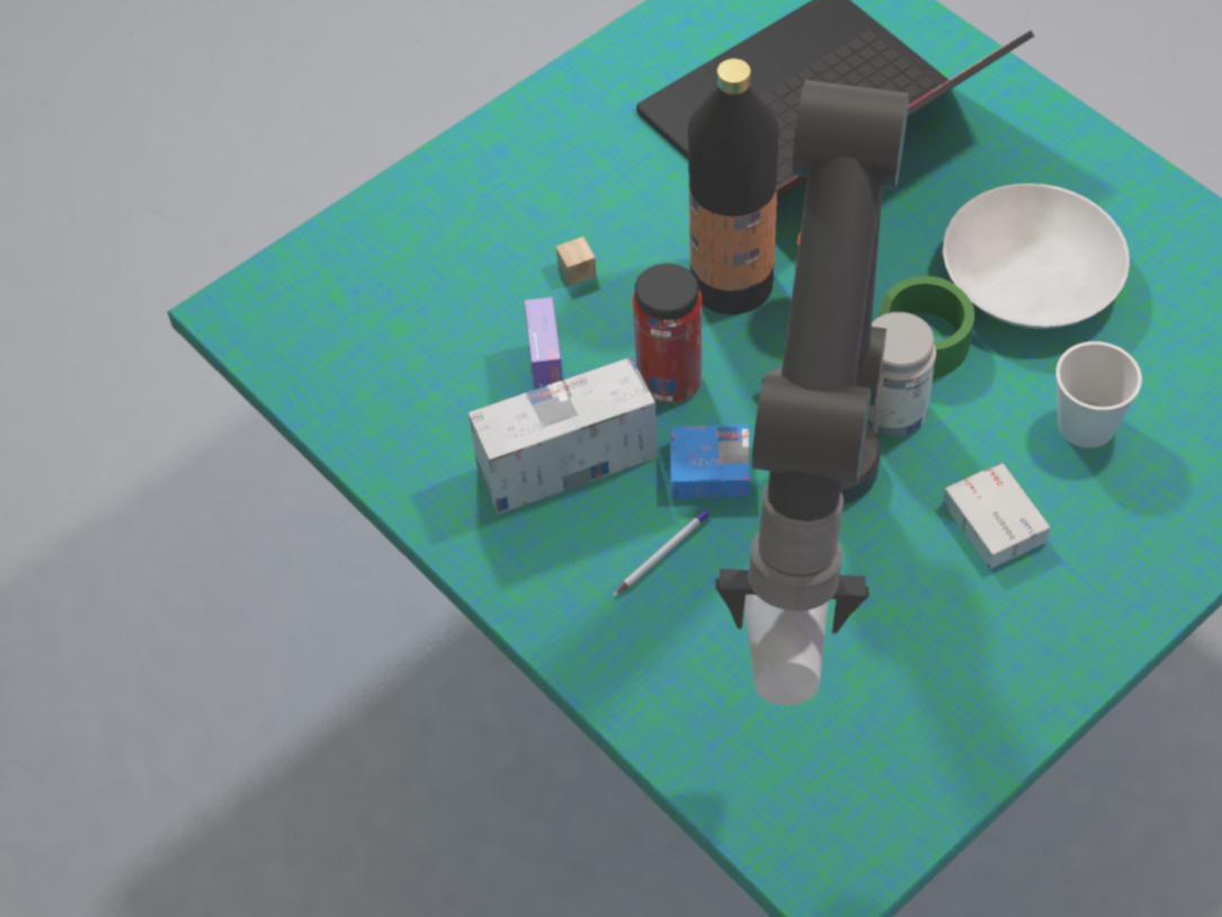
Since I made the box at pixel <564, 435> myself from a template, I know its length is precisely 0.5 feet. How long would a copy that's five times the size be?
2.5 feet
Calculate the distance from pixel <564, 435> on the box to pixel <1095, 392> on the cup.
1.5 feet
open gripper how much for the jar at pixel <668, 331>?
0.2 feet
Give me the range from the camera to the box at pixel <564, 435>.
5.5 feet
